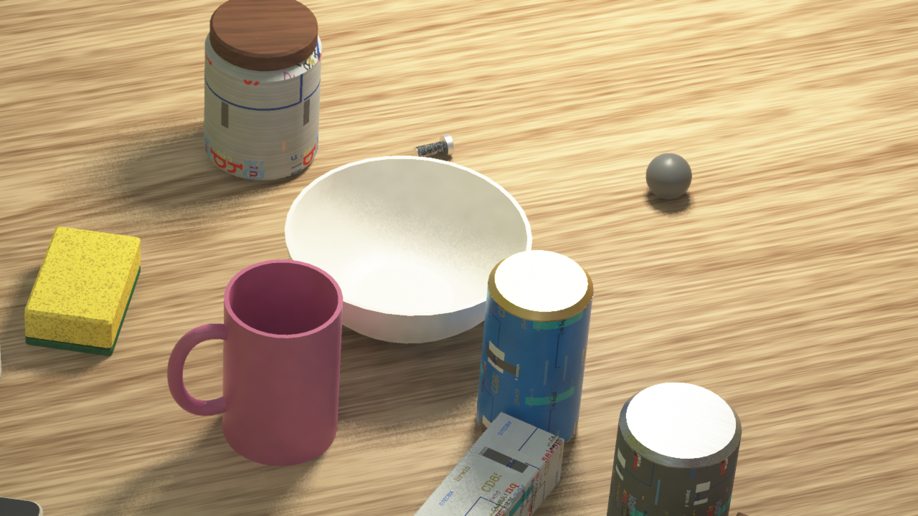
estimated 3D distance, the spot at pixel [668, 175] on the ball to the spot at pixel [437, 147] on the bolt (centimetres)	17
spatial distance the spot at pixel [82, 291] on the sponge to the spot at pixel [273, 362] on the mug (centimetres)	19
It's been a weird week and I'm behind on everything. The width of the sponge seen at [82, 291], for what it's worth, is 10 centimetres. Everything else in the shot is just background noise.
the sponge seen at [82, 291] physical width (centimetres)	10
